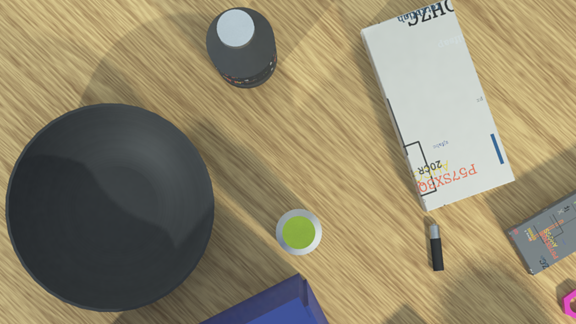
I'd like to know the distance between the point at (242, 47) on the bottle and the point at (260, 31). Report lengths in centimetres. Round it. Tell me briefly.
About 5cm.
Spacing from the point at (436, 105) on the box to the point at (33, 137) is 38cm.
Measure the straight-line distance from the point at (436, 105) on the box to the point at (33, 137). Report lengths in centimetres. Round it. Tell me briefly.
The stated value is 38cm.
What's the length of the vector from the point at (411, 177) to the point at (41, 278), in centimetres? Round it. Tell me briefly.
I get 37cm.
